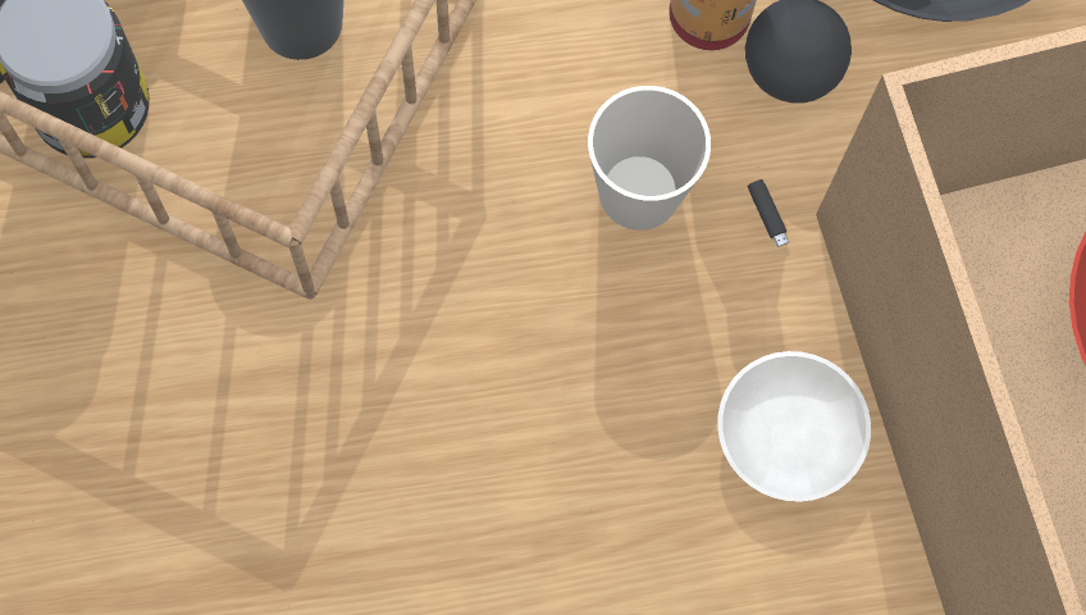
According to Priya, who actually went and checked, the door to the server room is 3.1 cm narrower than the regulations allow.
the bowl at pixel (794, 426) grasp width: 9.2 cm
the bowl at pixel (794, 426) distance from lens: 117.1 cm
